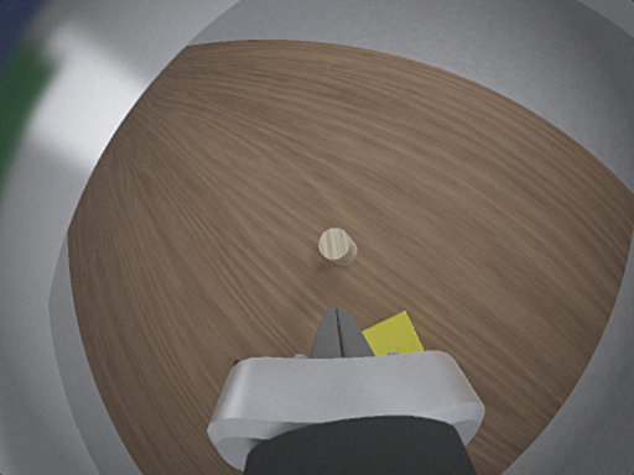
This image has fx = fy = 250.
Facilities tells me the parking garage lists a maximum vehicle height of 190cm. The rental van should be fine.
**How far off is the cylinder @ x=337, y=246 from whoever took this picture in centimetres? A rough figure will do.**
Around 27cm

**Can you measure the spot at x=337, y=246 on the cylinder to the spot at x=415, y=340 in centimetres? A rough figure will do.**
Around 13cm

